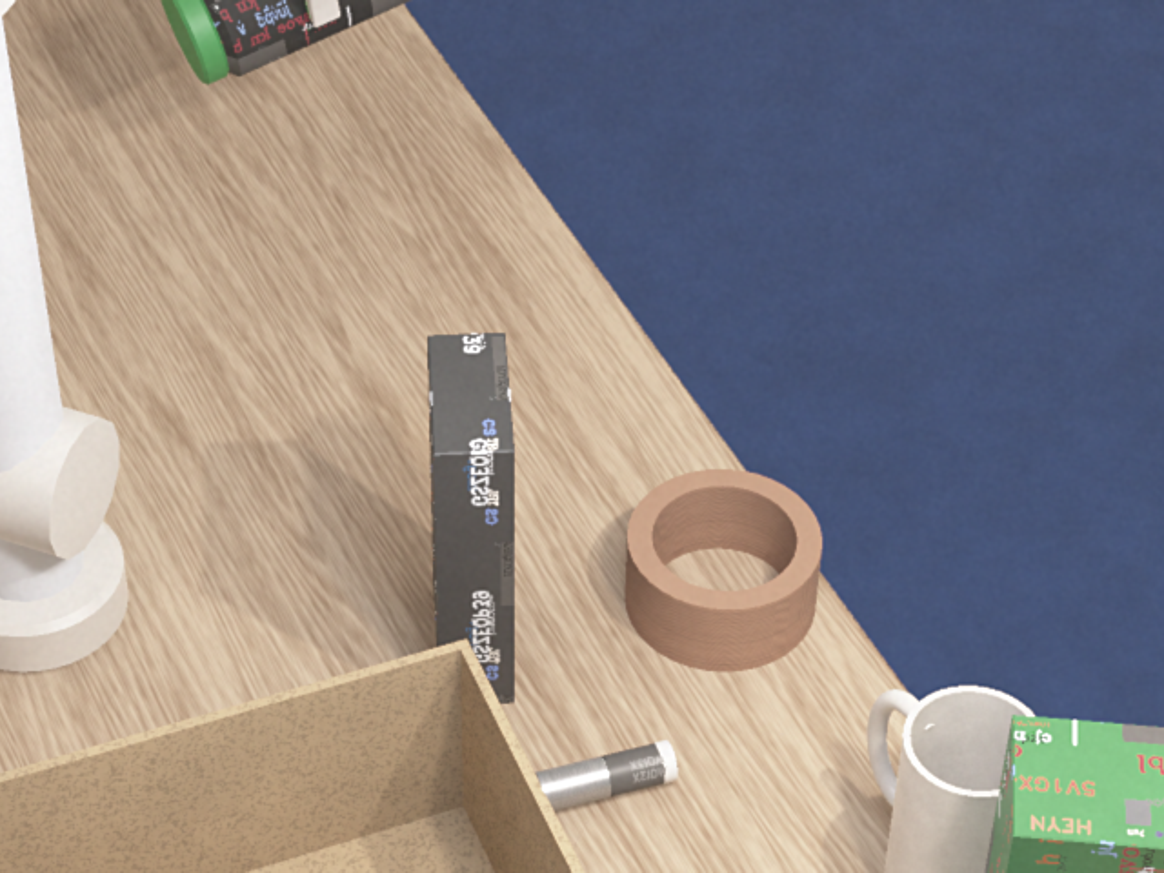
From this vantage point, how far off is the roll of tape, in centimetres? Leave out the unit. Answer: 157
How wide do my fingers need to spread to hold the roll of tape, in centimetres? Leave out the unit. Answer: 10
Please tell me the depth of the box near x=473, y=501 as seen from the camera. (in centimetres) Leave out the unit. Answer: 147
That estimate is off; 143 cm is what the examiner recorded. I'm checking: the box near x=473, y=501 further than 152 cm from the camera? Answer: No.
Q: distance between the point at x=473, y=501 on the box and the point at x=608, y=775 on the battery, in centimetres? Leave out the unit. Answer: 15
